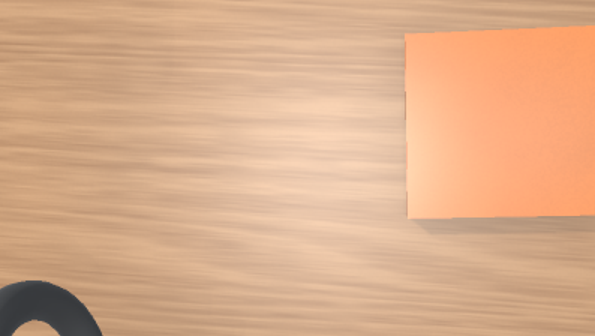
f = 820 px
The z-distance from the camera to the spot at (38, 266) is 24.8 cm.
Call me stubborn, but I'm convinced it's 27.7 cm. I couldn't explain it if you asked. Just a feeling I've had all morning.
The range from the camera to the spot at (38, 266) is 24.8 cm.
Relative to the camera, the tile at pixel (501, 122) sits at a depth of 22.7 cm.
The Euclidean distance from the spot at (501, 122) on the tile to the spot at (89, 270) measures 12.9 cm.
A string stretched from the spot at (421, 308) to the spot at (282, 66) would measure 8.1 cm.
